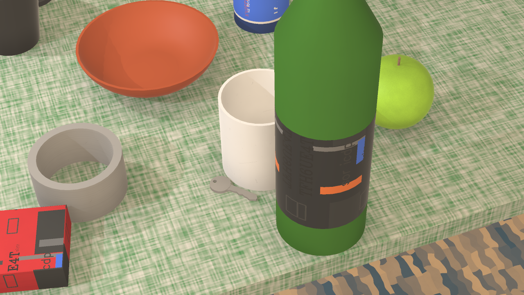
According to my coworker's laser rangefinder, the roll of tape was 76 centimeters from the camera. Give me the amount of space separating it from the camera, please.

76 centimeters.

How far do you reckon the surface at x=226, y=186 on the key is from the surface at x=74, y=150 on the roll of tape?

~13 centimeters.

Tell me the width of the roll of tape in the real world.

~7.1 centimeters.

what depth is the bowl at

~86.9 centimeters.

